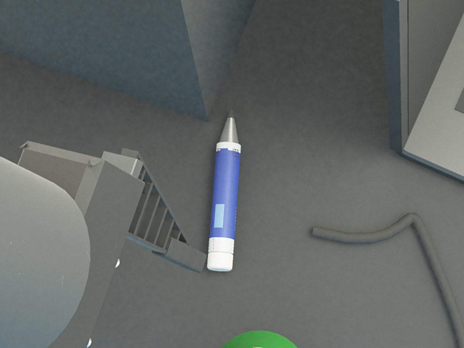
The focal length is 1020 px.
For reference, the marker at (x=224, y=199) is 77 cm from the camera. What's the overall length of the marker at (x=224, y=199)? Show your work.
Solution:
Depth = 77.0 cm (from the question)
Edges: (219, 271), (231, 110)
Size in pixels = √((231 − 219)² + (271 − 110)²) = 161 px
True size = depth × size in pixels ÷ focal length = 77.0 × 161 ÷ 1020 = 12.2 cm
